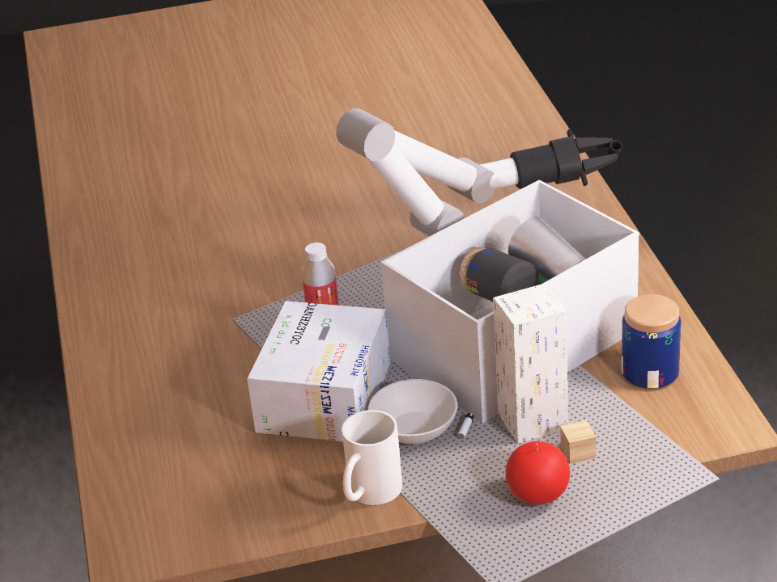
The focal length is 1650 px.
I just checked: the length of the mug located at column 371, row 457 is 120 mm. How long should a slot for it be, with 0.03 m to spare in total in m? Going by the figure you gave, it's 0.15 m.
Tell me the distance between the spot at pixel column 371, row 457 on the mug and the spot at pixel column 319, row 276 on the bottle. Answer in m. A string stretched from the spot at pixel column 371, row 457 on the mug to the spot at pixel column 319, row 276 on the bottle would measure 0.4 m.
